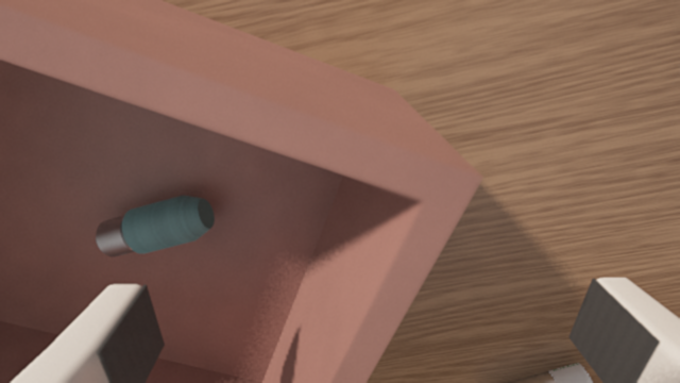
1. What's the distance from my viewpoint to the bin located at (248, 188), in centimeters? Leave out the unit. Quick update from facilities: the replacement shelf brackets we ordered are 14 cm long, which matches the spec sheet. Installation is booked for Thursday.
13.4
